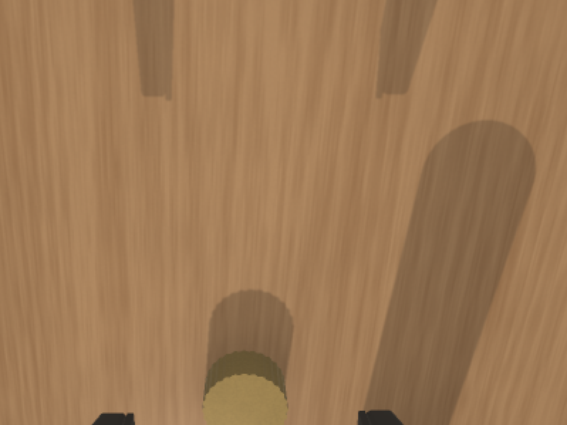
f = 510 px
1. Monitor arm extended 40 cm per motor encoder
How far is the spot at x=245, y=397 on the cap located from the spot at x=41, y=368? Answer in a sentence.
The spot at x=245, y=397 on the cap and the spot at x=41, y=368 are 6.2 cm apart.
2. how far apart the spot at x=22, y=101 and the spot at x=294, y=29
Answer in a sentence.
The vector from the spot at x=22, y=101 to the spot at x=294, y=29 has a length of 7 cm.
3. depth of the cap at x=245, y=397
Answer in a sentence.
Along the camera's viewing axis, the cap at x=245, y=397 is 14 cm out.
